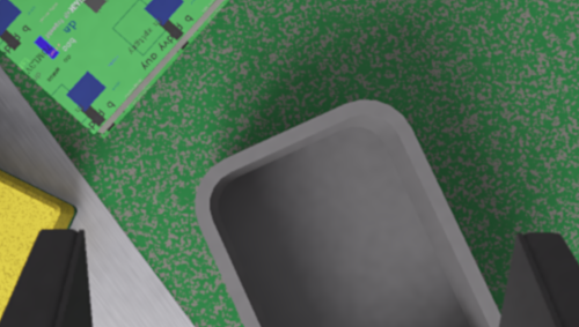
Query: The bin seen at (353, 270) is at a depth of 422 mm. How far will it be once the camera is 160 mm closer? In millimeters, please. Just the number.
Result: 262
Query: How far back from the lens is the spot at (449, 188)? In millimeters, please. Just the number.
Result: 427
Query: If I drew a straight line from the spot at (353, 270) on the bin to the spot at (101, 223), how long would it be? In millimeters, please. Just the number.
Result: 113
